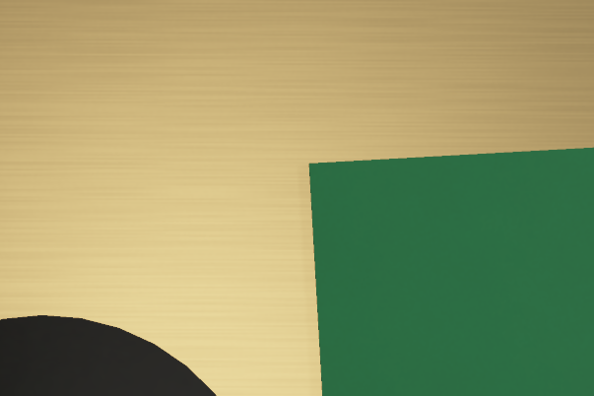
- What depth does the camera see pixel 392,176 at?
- It's roughly 27.2 inches from the lens.
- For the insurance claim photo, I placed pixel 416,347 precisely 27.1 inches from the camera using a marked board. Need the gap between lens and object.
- It's 27.1 inches.
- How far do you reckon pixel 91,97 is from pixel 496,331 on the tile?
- It comes to 3.1 inches.
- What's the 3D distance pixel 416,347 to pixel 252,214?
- It comes to 1.4 inches.
